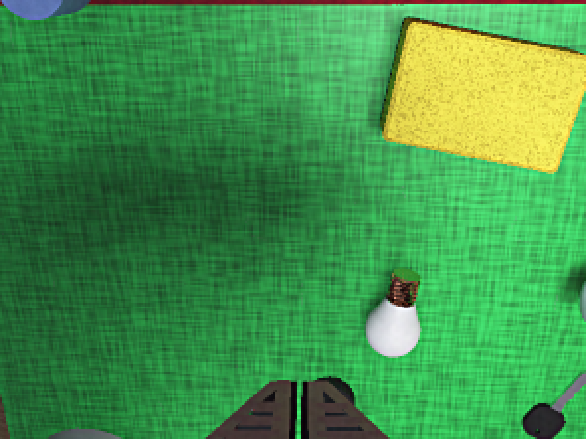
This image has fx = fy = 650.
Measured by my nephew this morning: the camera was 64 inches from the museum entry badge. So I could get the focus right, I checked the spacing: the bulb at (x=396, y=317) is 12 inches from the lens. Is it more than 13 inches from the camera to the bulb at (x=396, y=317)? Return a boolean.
False
